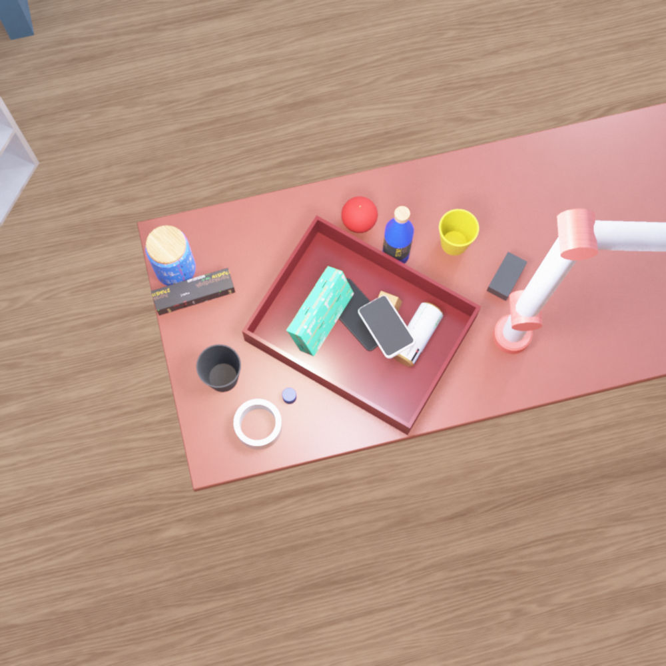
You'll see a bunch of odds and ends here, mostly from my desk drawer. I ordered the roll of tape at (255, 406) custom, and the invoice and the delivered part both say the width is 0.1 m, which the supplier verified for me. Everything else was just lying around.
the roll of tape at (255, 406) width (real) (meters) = 0.1
